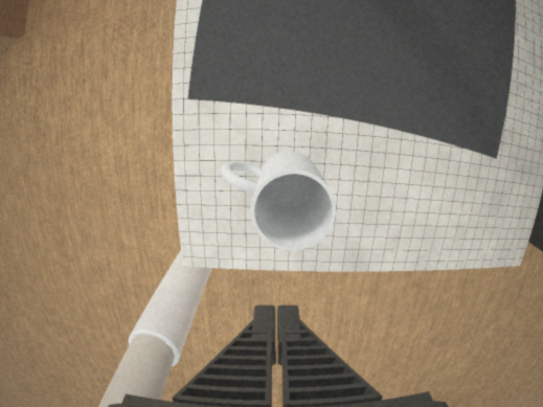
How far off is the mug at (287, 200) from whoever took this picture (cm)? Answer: The depth of the mug at (287, 200) is 34.4 cm.
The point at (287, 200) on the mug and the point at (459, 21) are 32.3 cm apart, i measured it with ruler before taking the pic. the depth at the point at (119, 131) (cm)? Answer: The point at (119, 131) has a depth from the camera of 104.4 cm.
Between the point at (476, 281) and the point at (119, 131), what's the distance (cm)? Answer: A straight line from the point at (476, 281) to the point at (119, 131) would be 180.4 cm long.
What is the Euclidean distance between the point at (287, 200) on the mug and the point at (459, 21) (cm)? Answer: The vector from the point at (287, 200) on the mug to the point at (459, 21) has a length of 32.3 cm.
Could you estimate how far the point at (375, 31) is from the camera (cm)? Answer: Measured from the camera, the point at (375, 31) is 28.3 cm away.
